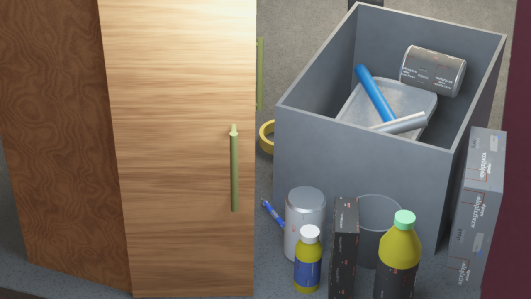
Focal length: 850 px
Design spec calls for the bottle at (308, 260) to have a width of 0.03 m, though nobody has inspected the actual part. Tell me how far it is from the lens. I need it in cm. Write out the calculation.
Actual size ≈ 4.2 cm
Edge pixels: (294, 258), (321, 259)
Size in pixels = √((321 - 294)² + (259 - 258)²) = 27 px
Distance from the camera = focal length · actual size / size in pixels = 850 · 4.2 / 27 = 132.2 cm
